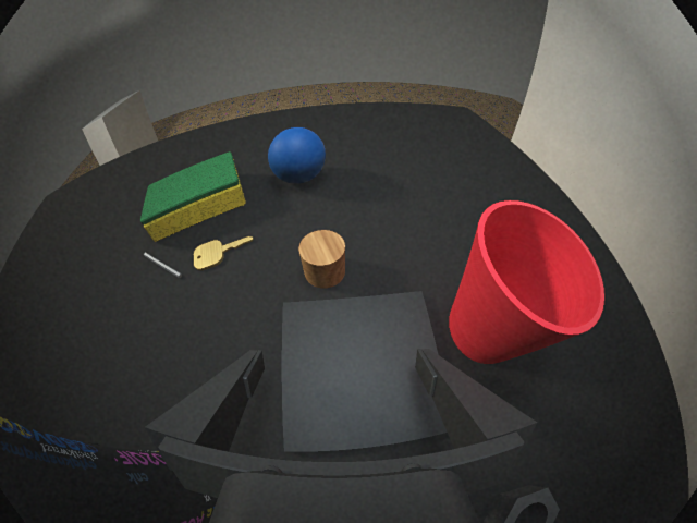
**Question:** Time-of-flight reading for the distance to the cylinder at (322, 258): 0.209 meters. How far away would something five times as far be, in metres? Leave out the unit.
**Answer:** 1.045

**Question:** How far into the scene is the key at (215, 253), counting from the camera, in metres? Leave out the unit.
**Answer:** 0.252

